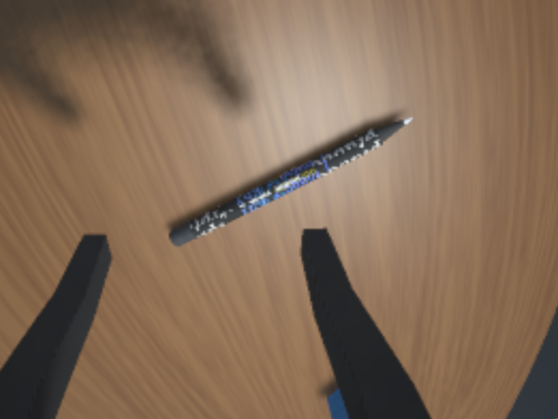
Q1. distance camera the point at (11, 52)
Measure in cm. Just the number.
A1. 15

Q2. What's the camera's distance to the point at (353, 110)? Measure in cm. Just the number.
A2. 19

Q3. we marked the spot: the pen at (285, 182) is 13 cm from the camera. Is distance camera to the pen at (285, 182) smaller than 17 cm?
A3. Yes.

